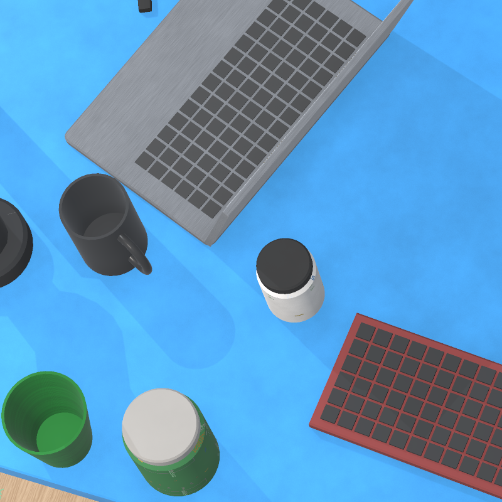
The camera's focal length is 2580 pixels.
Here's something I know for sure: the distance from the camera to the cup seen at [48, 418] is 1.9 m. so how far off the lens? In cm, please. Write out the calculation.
Depth = 190.0 cm (from the question)
No estimate is needed, so the answer is 190.0 cm.
